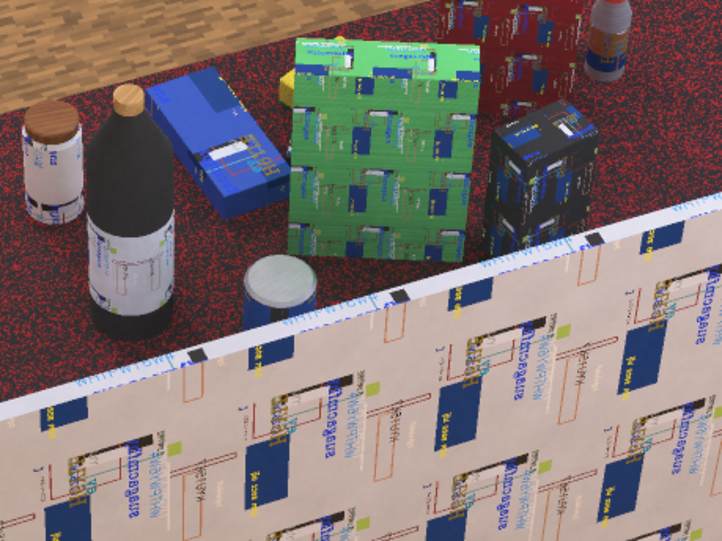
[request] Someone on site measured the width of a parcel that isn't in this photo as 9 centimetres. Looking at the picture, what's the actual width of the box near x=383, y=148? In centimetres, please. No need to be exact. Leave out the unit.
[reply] 19
